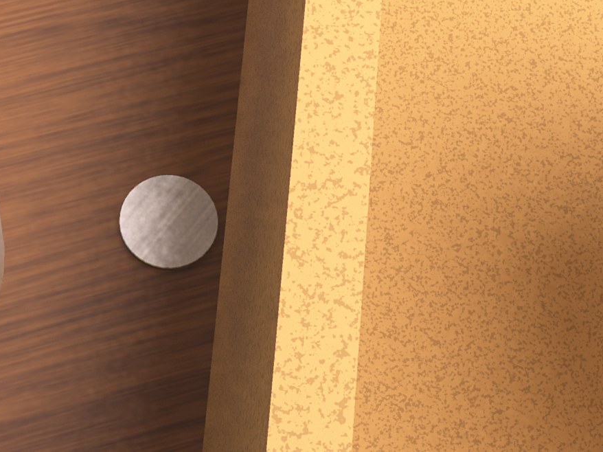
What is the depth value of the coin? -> 0.371 m
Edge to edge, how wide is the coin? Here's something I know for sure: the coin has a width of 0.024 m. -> 0.024 m
